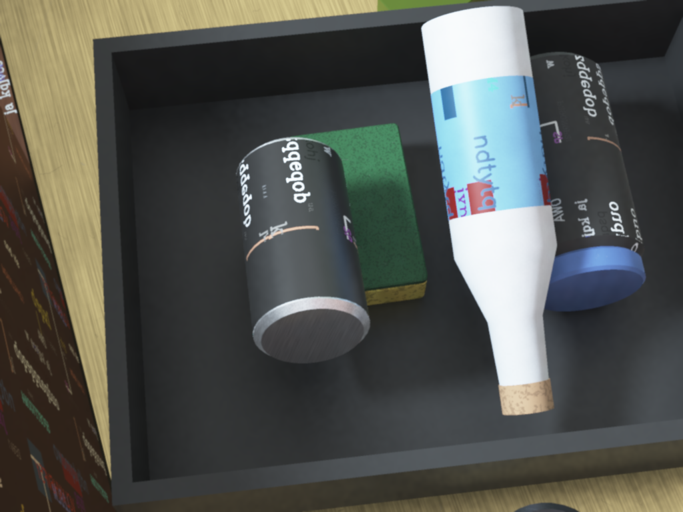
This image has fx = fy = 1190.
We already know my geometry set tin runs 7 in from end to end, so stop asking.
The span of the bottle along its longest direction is 9 in.
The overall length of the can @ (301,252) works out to 5 in.
